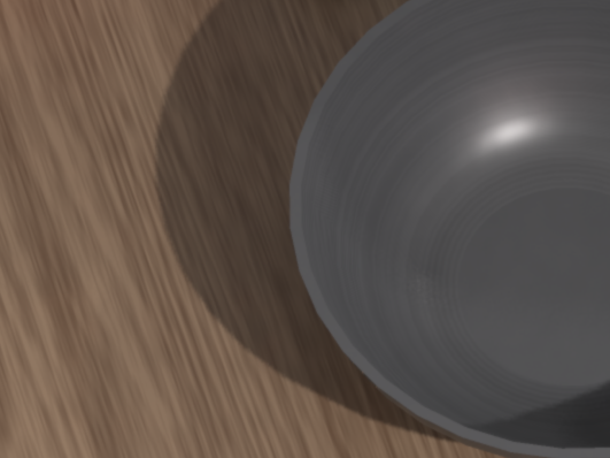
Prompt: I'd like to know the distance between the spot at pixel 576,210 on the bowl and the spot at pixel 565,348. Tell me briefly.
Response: ~0.04 m

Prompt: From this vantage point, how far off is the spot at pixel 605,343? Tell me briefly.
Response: 1.28 m.

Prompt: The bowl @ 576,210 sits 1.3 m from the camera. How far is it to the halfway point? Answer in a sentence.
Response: That comes to 0.65 m.

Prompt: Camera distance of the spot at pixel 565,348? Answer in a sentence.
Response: The camera is 1.28 m from the spot at pixel 565,348.

